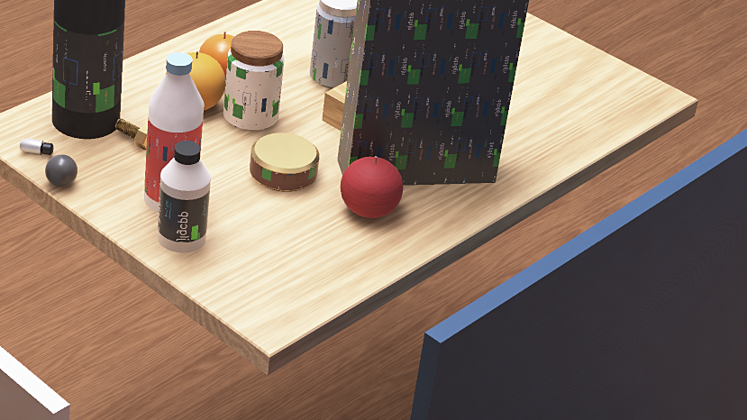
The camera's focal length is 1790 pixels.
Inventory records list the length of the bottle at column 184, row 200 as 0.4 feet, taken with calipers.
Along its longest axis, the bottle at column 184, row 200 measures 0.4 feet.
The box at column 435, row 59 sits 6.2 feet from the camera.
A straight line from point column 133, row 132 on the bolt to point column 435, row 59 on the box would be 1.2 feet long.
